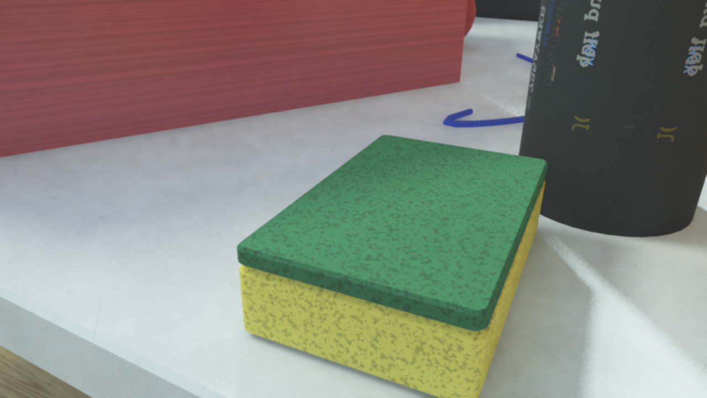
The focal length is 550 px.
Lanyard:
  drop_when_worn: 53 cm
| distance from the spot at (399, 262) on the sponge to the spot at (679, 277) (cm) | 11.4 |
